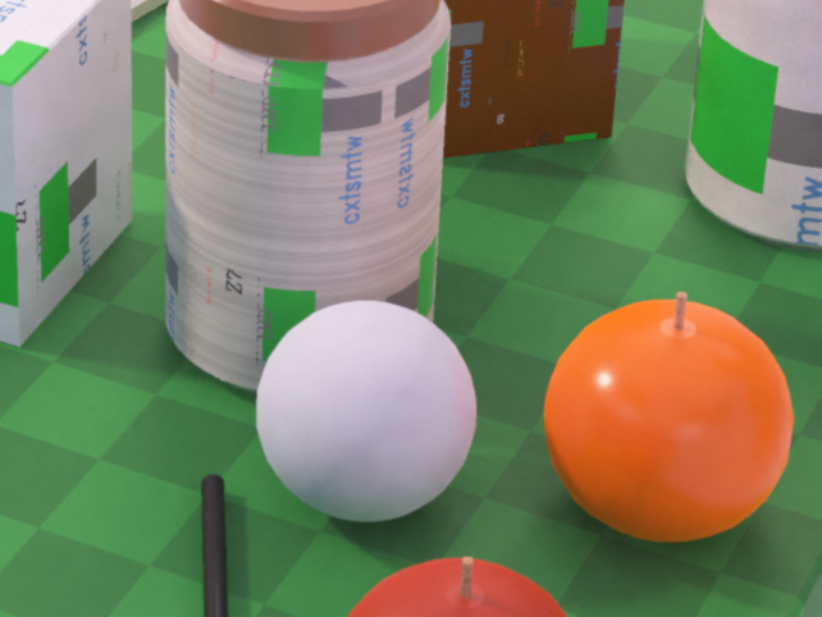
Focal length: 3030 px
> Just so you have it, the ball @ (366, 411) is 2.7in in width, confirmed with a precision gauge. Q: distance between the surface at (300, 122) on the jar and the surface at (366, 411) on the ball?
Approximately 3.8in
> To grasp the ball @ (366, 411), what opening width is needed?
2.7in
